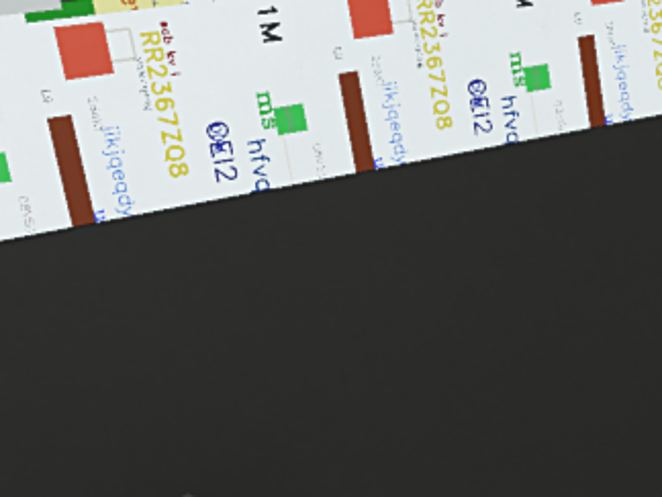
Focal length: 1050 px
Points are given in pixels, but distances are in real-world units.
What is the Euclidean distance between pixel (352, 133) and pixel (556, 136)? 4.4 cm
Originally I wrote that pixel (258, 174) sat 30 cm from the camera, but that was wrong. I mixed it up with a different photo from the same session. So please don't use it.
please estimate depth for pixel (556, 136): 21.4 cm
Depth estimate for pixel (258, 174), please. 19.4 cm
